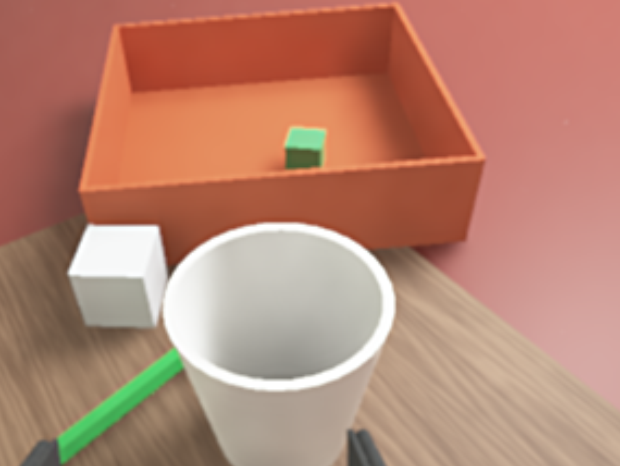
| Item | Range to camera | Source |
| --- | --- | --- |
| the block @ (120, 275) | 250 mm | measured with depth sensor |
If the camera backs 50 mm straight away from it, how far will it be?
300 mm
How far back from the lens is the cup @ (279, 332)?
236 mm
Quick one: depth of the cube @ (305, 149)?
335 mm
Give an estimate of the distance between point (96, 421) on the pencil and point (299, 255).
94 mm
